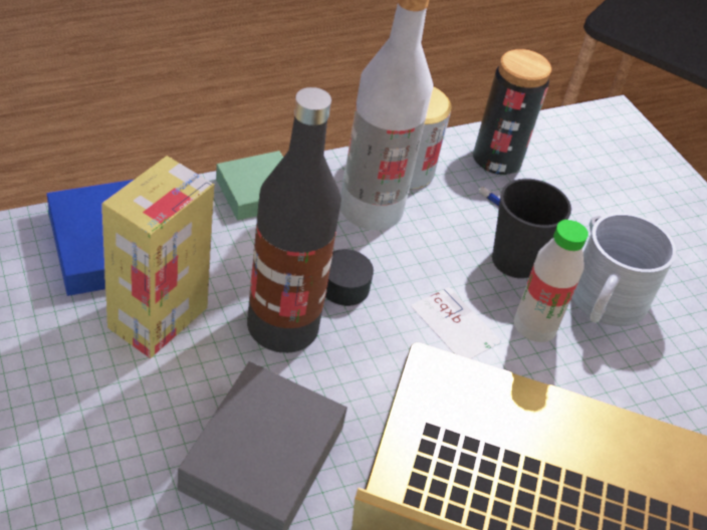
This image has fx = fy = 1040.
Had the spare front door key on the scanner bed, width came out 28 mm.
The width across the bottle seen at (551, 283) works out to 44 mm.
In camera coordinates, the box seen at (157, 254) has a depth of 947 mm.
